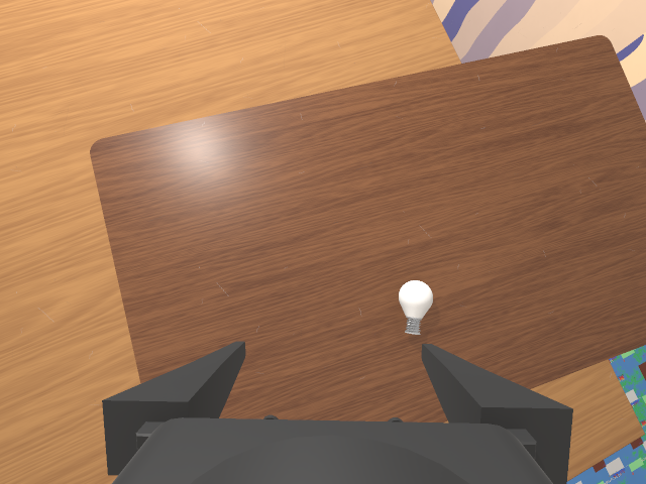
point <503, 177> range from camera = 33.9 centimetres.
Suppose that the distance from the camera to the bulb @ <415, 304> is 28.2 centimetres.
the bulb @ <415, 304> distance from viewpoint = 28.2 centimetres.
